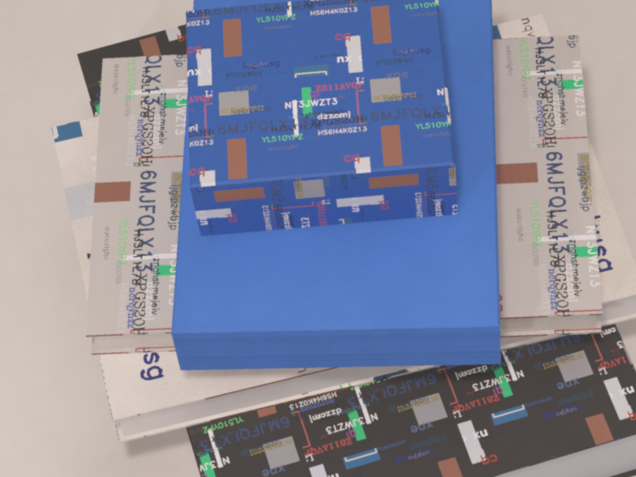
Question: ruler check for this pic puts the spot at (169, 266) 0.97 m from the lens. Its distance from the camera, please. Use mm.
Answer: The camera is 970 millimetres from the spot at (169, 266).

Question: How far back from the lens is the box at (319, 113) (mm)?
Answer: The depth is 924 millimetres.

